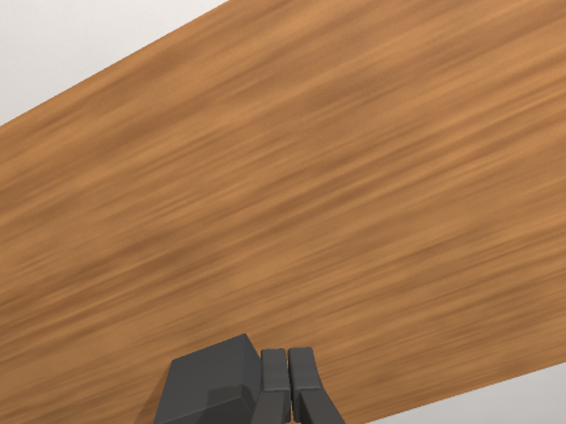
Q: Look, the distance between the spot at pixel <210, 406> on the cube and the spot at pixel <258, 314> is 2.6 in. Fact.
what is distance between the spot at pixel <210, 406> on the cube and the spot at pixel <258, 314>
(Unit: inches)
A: Based on your figure, 2.6 in.
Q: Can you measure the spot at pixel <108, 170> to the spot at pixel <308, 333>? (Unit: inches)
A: It comes to 6.3 in.
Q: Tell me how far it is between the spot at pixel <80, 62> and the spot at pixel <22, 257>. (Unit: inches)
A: It comes to 4.8 in.
